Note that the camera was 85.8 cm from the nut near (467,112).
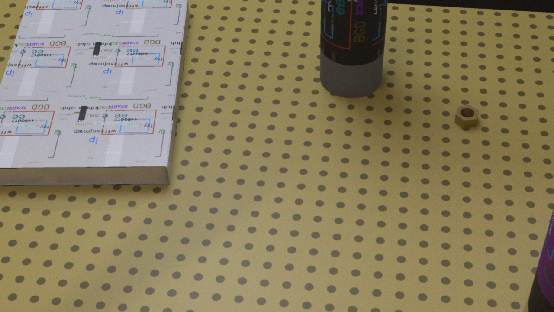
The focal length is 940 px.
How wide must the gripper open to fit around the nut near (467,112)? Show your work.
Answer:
Distance = 85.8 cm (your figure)
Opposite edges: (456, 113), (477, 119)
Span in pixels = sqrt((477 - 456)**2 + (119 - 113)**2) = 22 px
Actual span = distance * span in pixels / focal length = 85.8 * 22 / 940 = 2.0 cm
